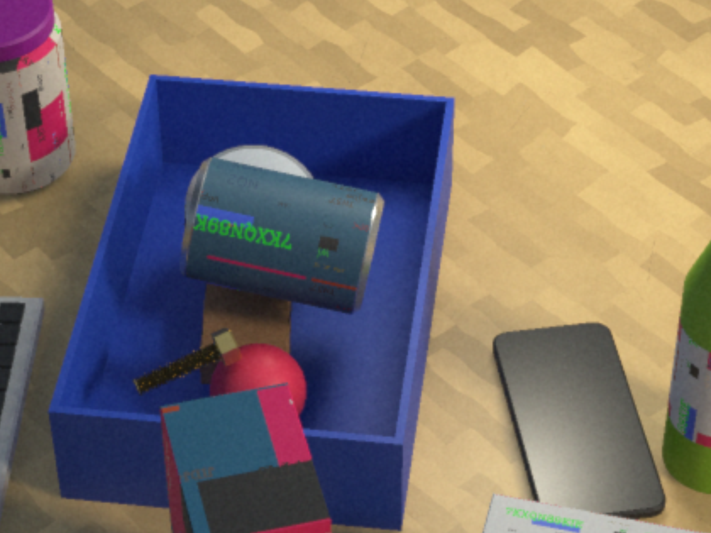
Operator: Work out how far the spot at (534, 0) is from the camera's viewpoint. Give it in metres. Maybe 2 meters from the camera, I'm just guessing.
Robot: approx. 1.67 meters
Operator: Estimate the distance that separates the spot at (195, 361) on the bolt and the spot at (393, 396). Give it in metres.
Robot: approx. 0.13 meters
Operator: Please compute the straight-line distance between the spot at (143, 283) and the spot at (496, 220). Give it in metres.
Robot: approx. 0.24 meters
